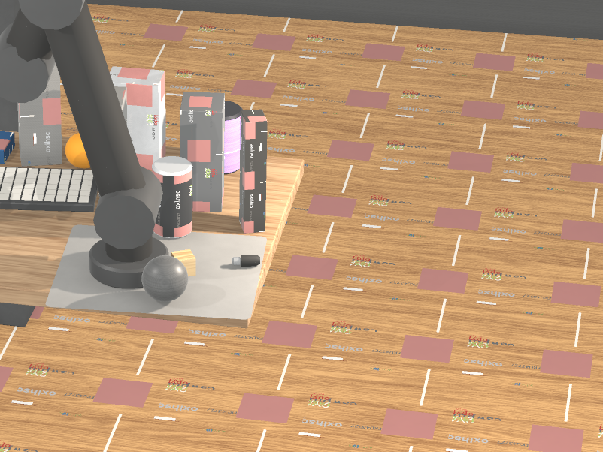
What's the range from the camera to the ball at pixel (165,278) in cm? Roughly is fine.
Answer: Looks like 380 cm.
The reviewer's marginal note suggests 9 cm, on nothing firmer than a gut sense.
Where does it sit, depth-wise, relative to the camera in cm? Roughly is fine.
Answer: The camera is 380 cm from the ball at pixel (165,278).
